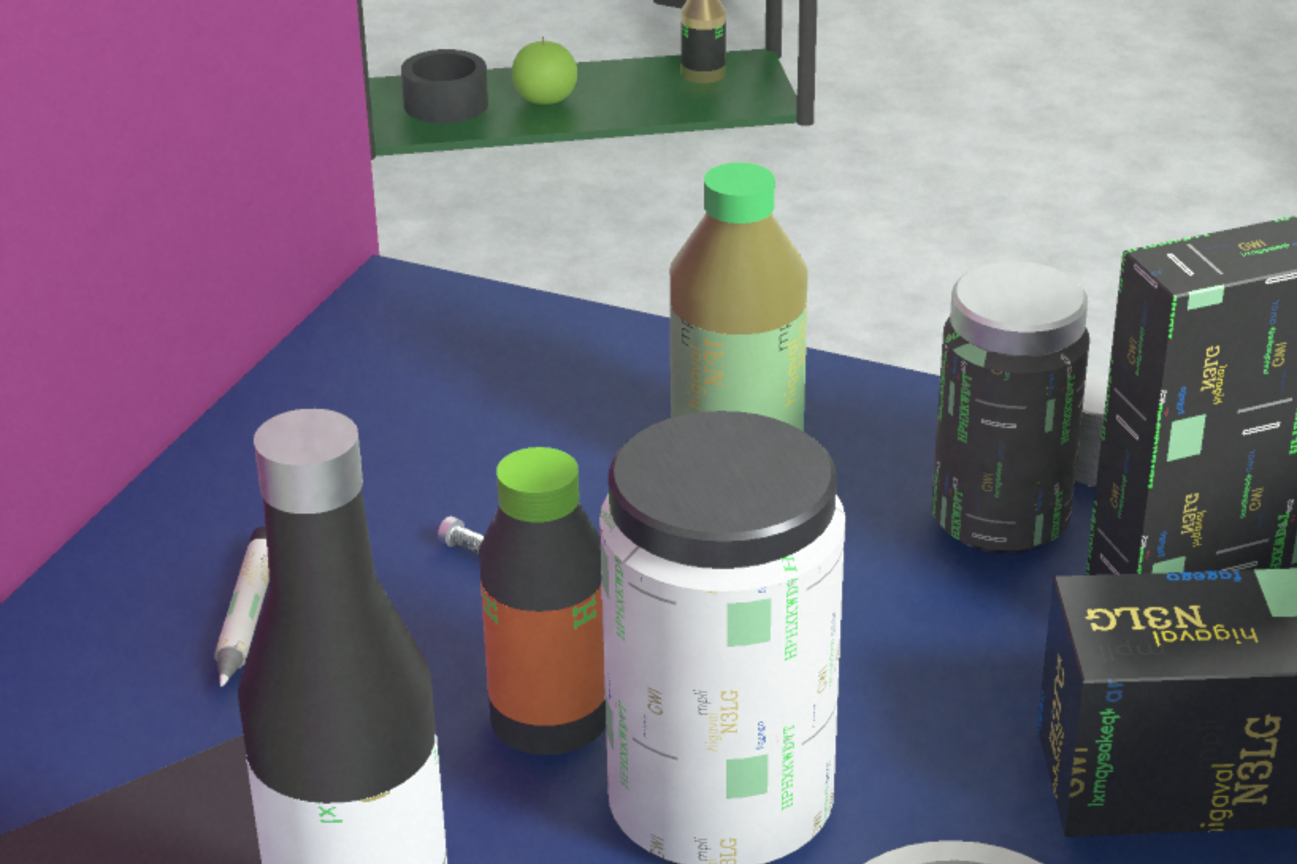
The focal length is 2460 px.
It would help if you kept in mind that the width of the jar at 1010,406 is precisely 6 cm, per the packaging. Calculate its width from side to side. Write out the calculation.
True size = 6.0 cm (given)
So the width is 6.0 cm.
